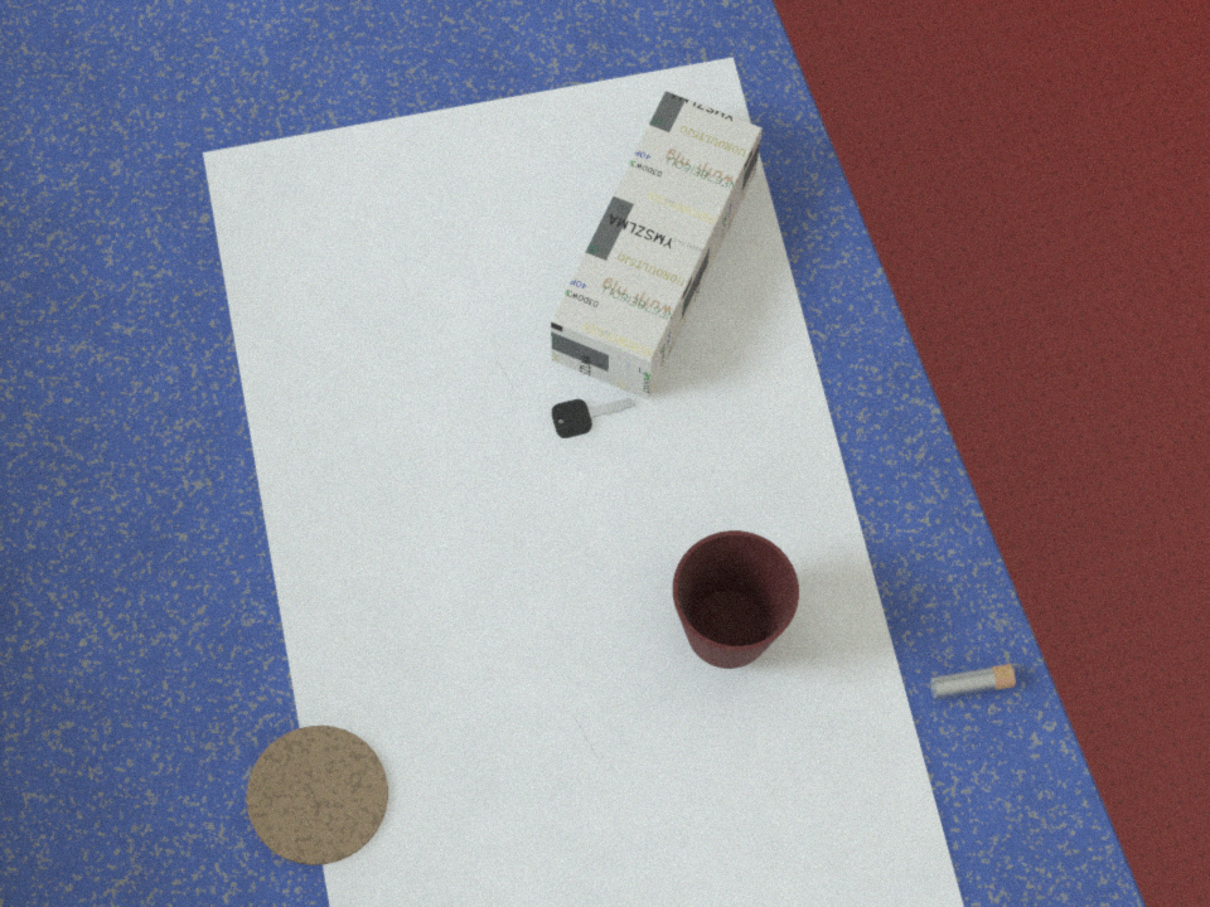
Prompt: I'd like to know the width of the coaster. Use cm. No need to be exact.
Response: 8 cm

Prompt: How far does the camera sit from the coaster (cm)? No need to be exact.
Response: 136 cm

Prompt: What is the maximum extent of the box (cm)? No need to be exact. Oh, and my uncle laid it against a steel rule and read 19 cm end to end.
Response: 19 cm

